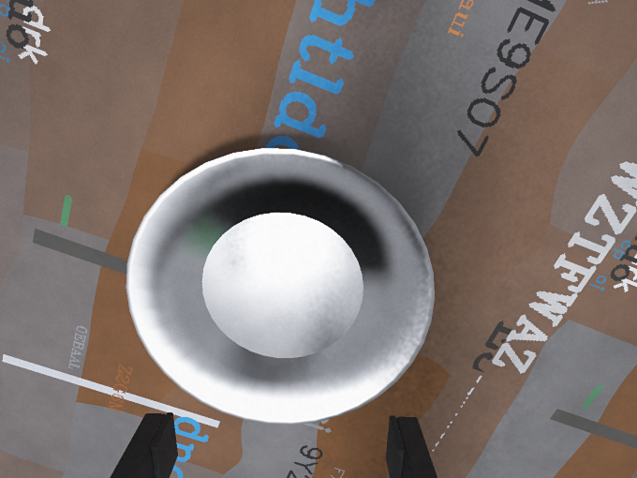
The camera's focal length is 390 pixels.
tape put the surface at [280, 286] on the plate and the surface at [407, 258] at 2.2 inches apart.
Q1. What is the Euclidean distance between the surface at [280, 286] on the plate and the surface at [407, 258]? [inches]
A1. 2.2 inches.

